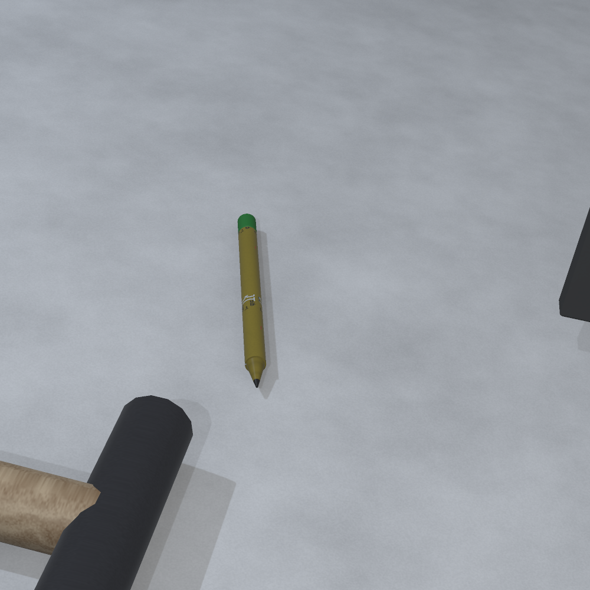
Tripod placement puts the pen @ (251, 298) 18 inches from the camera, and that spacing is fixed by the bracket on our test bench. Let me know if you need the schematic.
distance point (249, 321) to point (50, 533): 5 inches
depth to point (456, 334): 18.6 inches
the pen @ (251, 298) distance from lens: 18 inches
